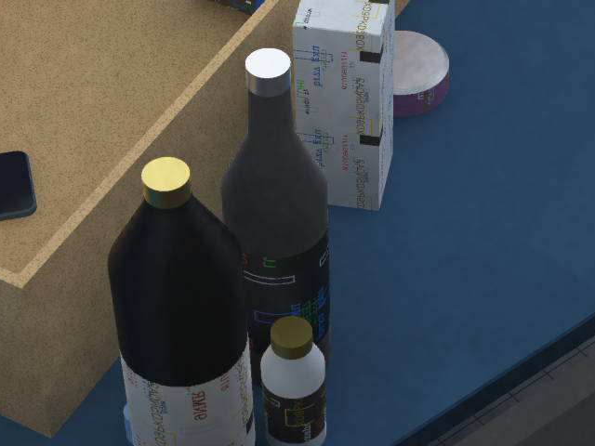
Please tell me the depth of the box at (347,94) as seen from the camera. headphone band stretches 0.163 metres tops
Roughly 1.474 metres
